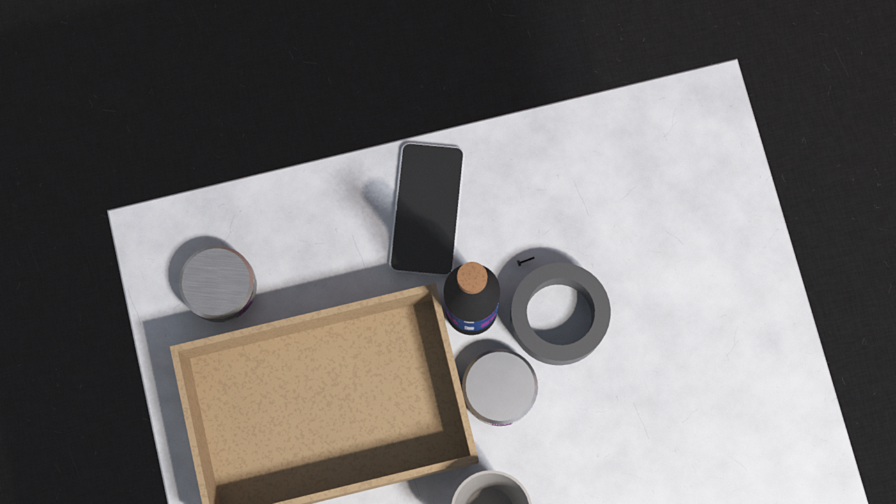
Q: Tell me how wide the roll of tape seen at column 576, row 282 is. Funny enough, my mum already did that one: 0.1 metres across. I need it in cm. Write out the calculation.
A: True size ~ 10.0 cm, as given
Answer: 10.0 cm
